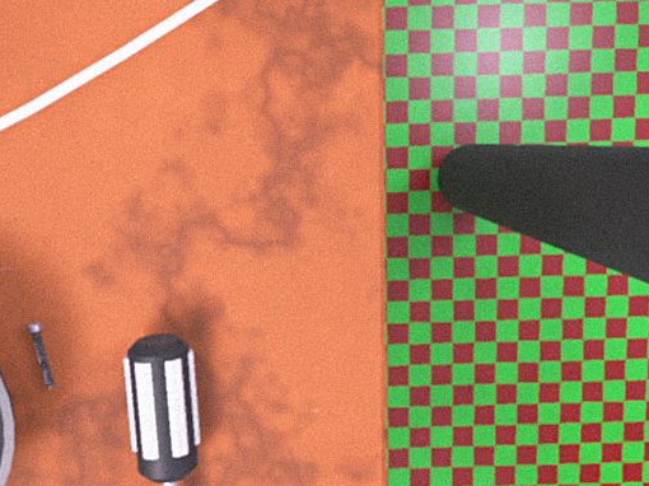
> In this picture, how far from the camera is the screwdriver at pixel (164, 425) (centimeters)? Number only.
22.7
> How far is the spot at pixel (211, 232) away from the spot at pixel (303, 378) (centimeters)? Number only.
5.9
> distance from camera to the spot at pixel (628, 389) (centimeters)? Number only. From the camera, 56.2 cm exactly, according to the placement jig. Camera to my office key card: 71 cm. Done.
56.2
